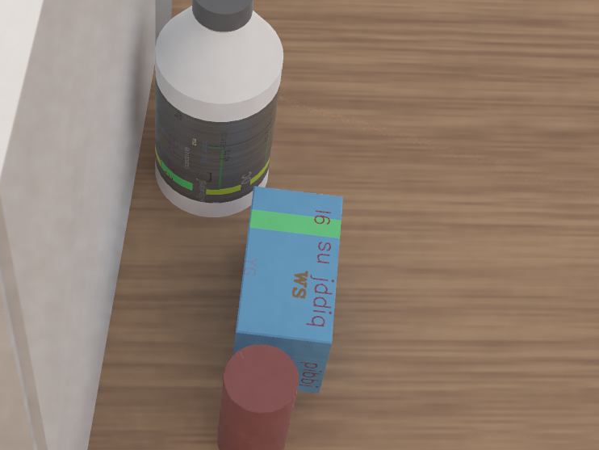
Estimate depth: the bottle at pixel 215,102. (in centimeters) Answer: It's about 64.1cm away.
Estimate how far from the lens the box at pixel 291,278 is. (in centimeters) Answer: That's 64.6cm.
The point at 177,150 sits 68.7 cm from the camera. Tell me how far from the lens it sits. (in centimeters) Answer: Depth: 68.7cm.
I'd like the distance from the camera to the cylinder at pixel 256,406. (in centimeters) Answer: 59.1cm.
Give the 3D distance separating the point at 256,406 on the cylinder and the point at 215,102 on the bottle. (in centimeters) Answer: I get 15.6cm.
